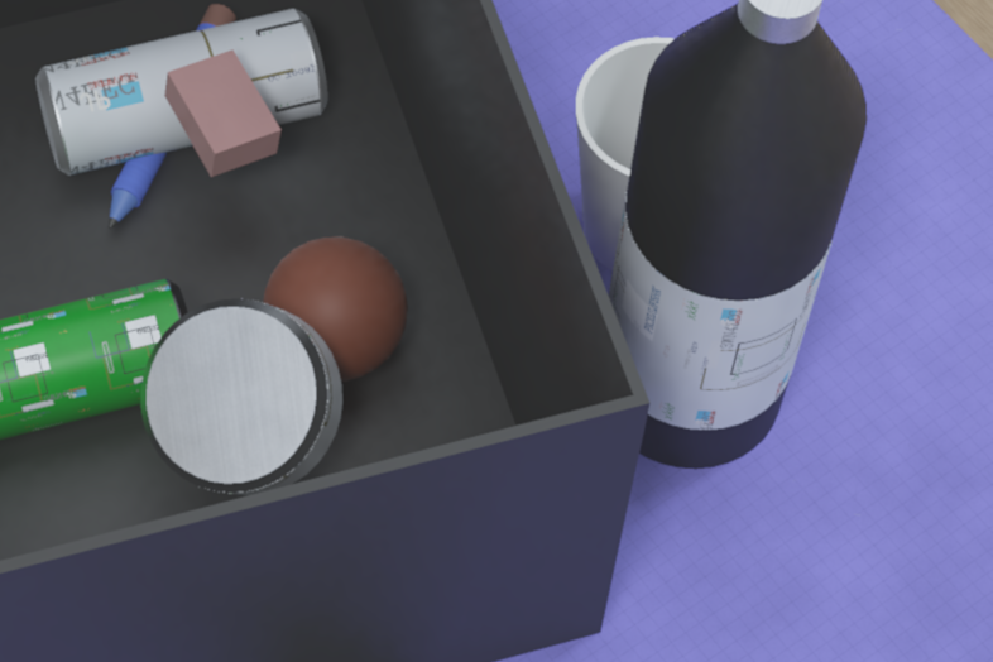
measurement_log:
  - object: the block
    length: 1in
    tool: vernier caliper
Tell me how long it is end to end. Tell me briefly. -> It's 1in long.
